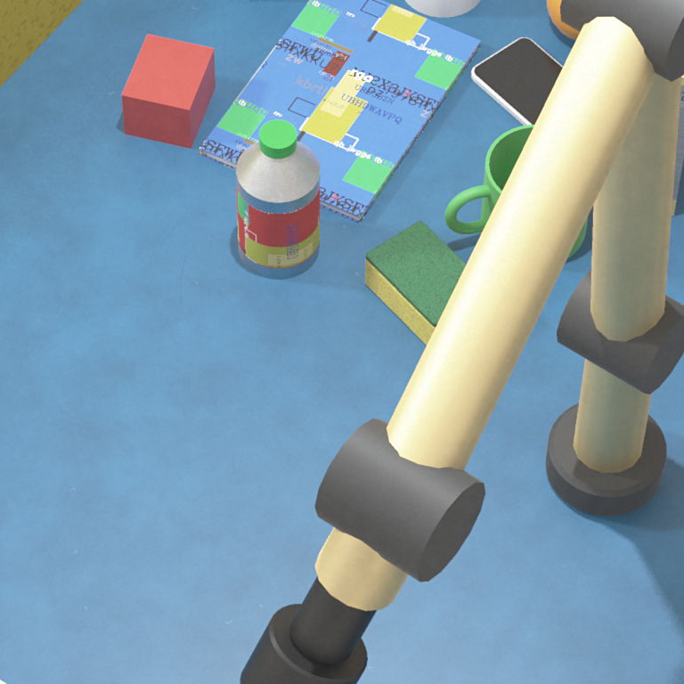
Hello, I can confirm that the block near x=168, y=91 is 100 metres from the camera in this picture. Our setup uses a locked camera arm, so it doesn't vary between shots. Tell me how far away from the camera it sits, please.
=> It looks closer to 2.4 metres, so I'd double-check that 100 metres.
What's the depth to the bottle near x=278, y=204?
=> 2.2 metres
